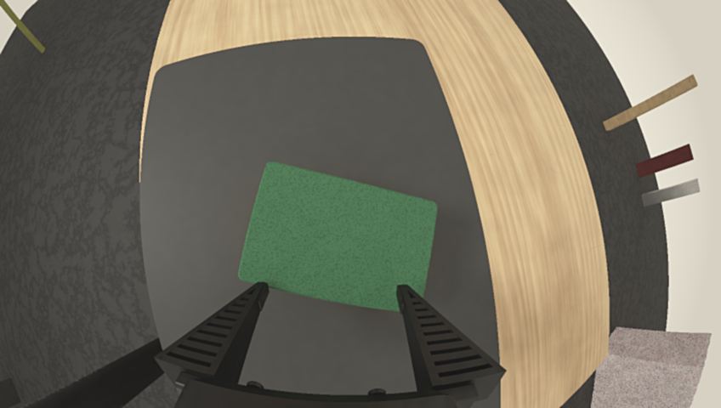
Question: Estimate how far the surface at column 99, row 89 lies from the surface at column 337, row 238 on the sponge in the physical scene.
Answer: 172.8 cm

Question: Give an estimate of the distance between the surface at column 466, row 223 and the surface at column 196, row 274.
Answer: 21.5 cm

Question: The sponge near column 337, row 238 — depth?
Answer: 14.1 cm

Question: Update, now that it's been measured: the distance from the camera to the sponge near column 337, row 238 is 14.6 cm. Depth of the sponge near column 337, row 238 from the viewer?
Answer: 14.6 cm

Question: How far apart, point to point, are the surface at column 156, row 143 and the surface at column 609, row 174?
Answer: 269.1 cm

